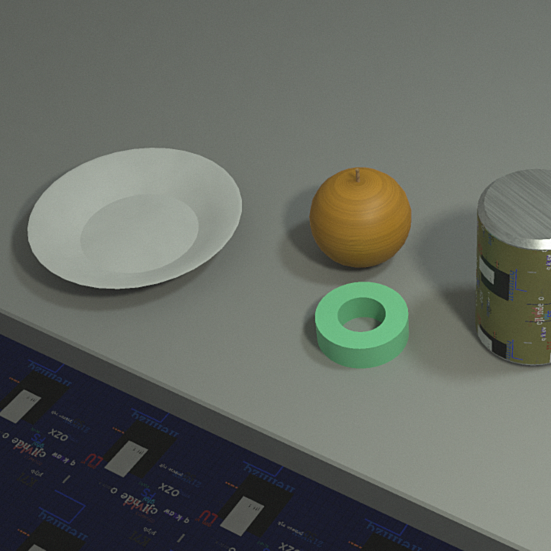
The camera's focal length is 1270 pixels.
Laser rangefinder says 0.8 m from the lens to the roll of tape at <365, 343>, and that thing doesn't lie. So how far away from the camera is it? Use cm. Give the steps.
Distance ≈ 80.0 cm (as stated)
So the depth is 80.0 cm.
